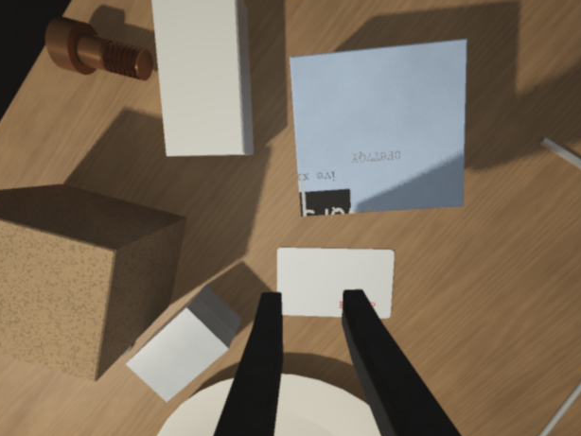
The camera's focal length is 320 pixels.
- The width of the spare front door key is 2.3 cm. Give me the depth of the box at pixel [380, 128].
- 15.8 cm
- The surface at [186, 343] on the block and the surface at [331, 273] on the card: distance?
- 11.2 cm
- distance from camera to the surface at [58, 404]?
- 27.6 cm
